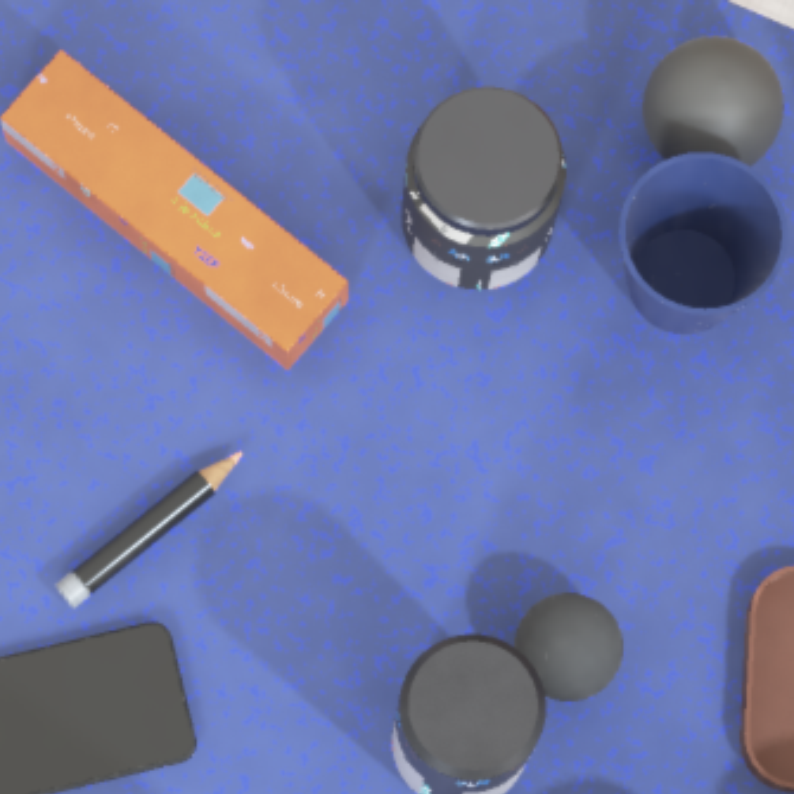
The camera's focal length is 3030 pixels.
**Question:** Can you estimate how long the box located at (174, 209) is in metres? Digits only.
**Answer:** 0.19

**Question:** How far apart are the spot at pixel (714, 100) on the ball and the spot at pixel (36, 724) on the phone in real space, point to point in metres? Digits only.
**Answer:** 0.44

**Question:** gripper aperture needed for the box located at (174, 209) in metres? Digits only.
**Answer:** 0.05

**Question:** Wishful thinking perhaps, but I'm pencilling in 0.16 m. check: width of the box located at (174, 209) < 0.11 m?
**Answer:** yes

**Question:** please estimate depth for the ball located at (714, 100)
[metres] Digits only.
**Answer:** 1.46

